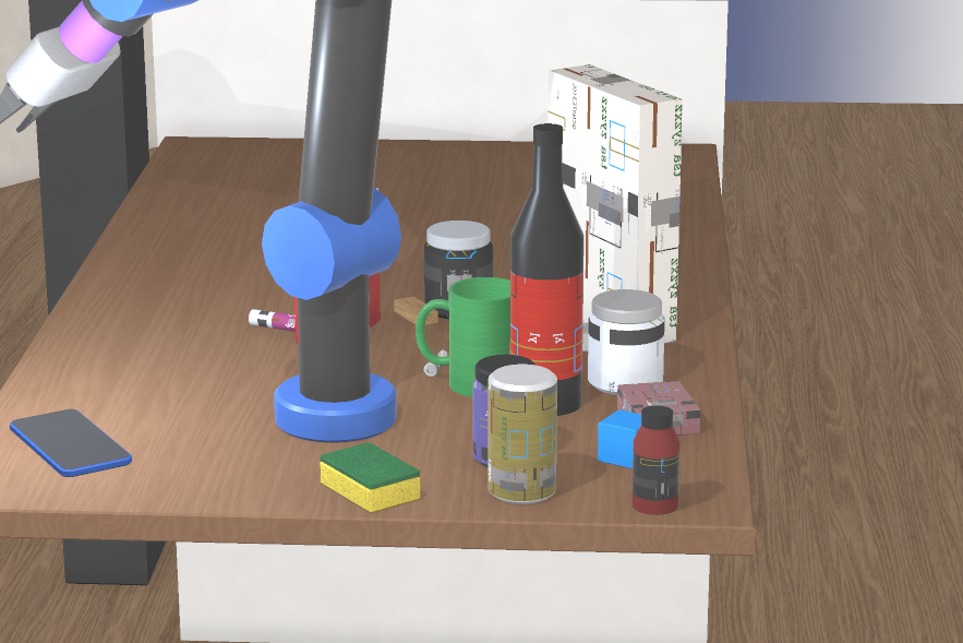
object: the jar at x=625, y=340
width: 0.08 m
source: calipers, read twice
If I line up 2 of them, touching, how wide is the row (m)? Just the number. 0.16
